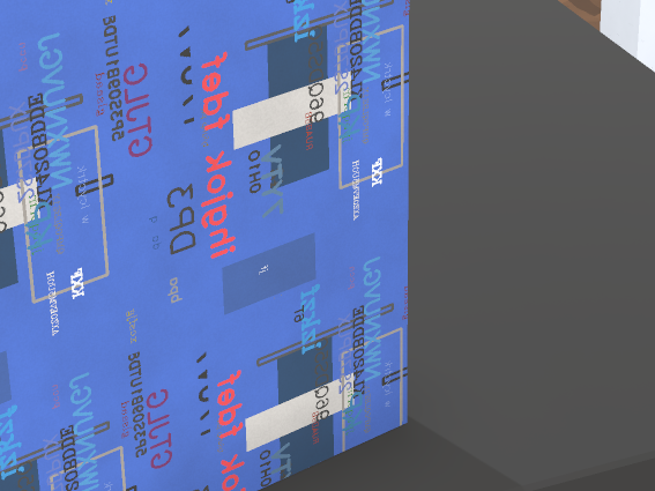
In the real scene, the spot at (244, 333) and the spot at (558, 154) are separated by 12.7 inches, point to point.
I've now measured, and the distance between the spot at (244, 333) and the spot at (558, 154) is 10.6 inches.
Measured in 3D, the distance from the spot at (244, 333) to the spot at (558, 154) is 10.6 inches.
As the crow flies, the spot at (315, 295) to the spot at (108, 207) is 3.6 inches.
